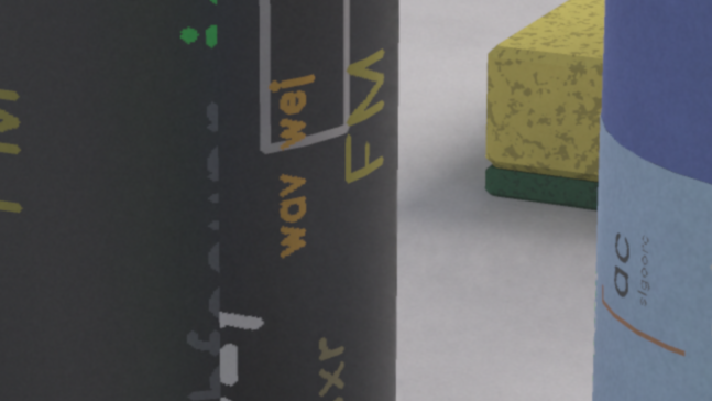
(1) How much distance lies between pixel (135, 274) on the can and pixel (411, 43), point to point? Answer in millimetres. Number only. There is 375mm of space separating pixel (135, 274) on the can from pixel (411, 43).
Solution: 375
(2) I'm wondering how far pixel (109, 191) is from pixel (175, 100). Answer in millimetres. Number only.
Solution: 15
